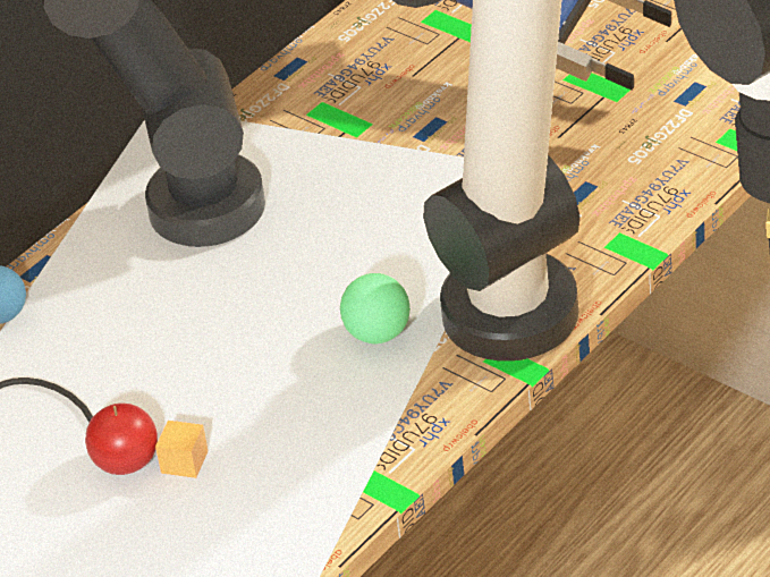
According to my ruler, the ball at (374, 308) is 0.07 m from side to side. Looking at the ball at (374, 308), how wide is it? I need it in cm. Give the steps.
Physical size = 7.0 cm (as stated)
There's nothing to calculate: the width is 7.0 cm.
